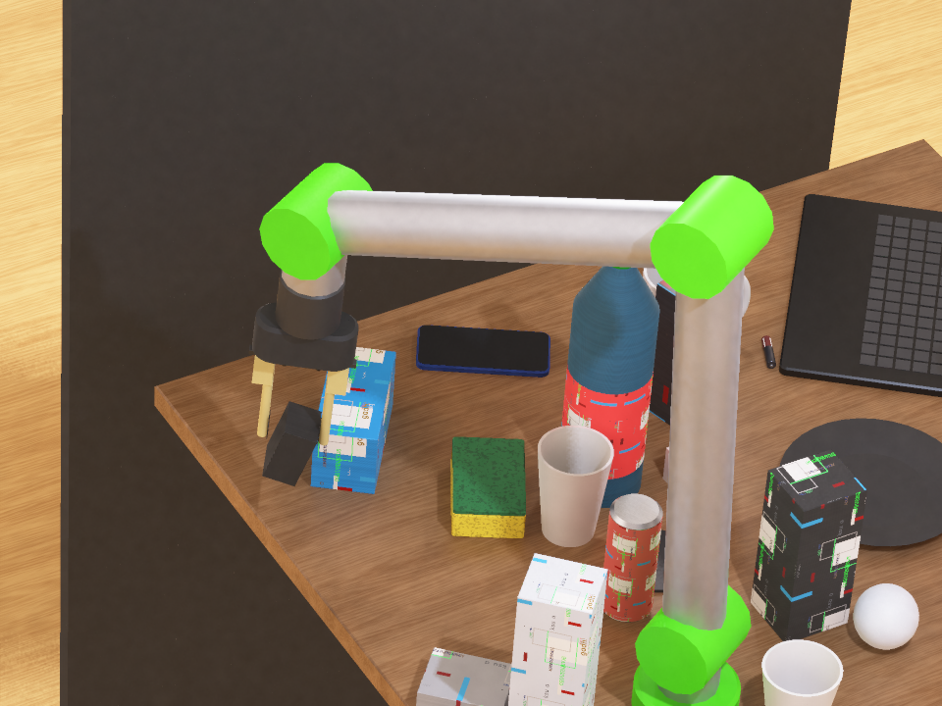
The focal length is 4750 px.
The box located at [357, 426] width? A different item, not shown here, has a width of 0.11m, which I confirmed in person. about 0.06m
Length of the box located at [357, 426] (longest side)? about 0.16m
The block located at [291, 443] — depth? about 4.75m
